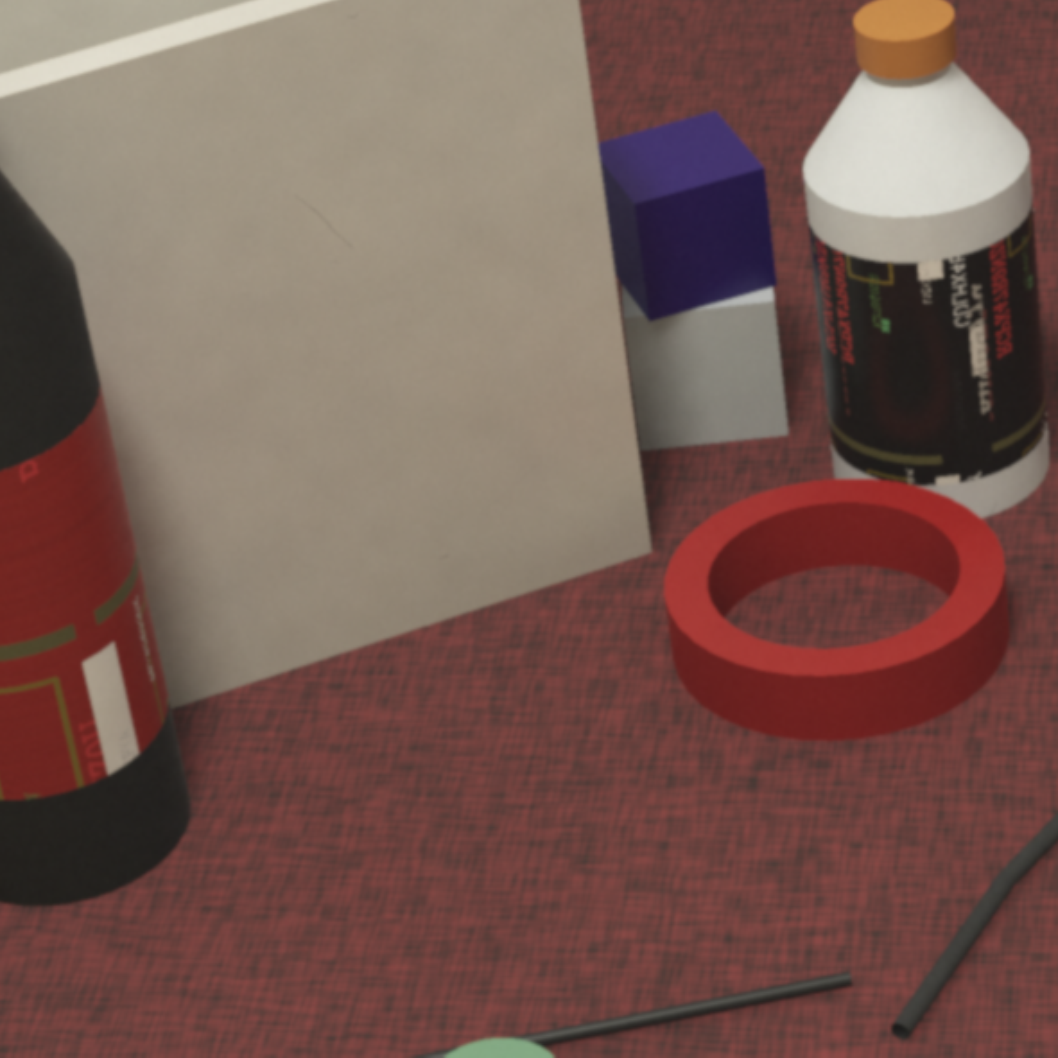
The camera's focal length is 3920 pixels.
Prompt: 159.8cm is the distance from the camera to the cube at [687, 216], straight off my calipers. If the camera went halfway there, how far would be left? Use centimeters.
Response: 79.9cm

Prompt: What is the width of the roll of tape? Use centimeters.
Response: 12.8cm

